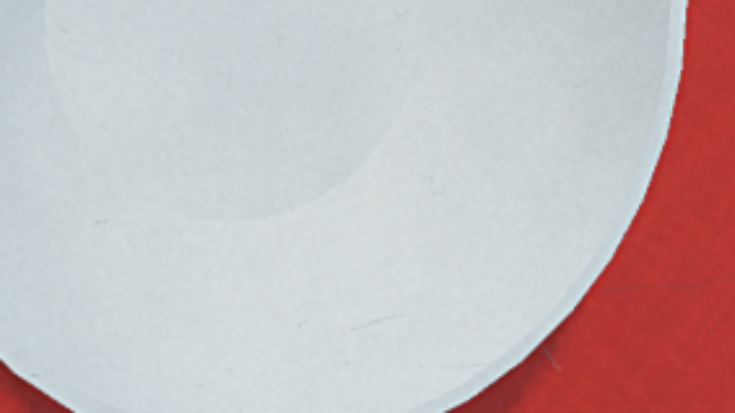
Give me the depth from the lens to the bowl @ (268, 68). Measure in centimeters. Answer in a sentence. The bowl @ (268, 68) sits 20.3 centimetres from the camera.
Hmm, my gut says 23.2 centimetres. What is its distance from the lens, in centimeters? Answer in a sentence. Seen from the camera, the bowl @ (268, 68) lies at a depth of 20.3 centimetres.
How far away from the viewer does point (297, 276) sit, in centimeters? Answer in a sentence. Point (297, 276) is at a depth of 20.4 centimetres.
